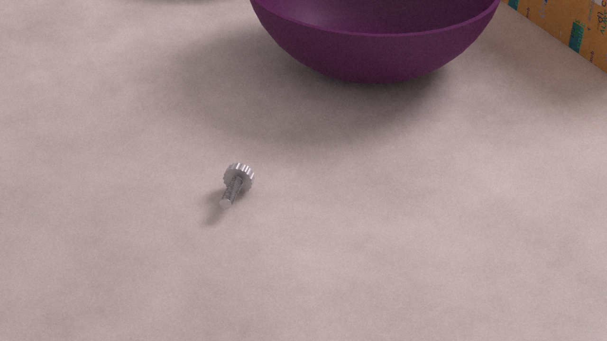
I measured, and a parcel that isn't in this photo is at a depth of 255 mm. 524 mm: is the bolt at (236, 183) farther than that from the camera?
No.

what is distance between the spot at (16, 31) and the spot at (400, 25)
Roughly 241 mm in a straight line.

